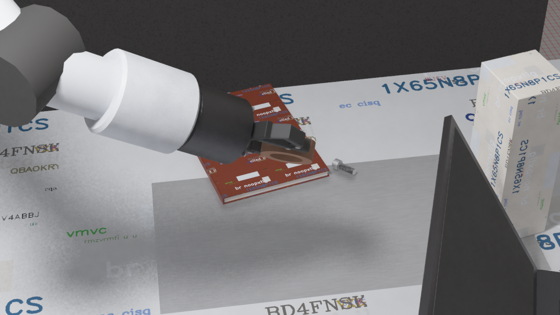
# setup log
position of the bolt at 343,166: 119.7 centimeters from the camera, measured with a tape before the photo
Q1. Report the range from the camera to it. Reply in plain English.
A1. The stated value is 119.7 centimeters.

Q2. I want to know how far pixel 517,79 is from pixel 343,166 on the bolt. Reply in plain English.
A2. Straight line: 26.8 centimeters.

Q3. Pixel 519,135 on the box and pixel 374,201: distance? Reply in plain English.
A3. It comes to 21.4 centimeters.

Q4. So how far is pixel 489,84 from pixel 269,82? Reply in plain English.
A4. It comes to 64.2 centimeters.

